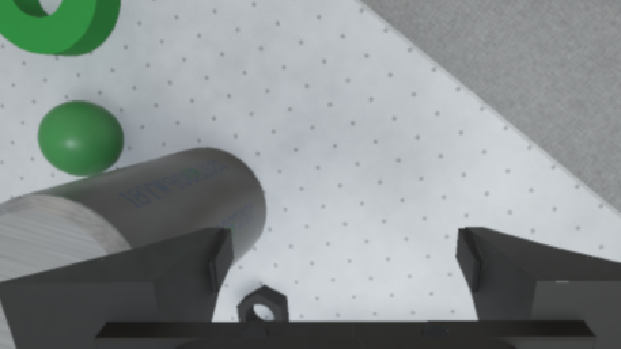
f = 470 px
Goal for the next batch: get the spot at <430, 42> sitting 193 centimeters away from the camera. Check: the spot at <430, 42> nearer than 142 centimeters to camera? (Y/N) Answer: Y.
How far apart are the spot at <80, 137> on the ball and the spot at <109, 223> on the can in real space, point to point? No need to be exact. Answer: 11 centimeters.
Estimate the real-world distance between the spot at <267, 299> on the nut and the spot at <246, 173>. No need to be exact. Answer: 7 centimeters.
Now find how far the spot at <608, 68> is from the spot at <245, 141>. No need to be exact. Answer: 103 centimeters.
